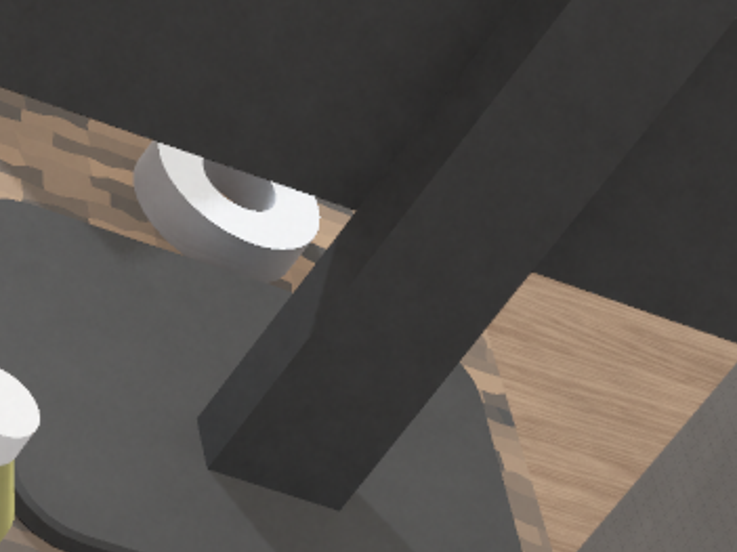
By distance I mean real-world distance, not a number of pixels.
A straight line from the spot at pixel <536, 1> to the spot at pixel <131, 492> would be 0.7 feet long.
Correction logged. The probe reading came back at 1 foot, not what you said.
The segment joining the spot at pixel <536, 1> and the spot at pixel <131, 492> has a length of 1 foot.
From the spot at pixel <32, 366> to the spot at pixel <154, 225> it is 0.6 feet.
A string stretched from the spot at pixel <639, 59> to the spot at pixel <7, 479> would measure 1.2 feet.
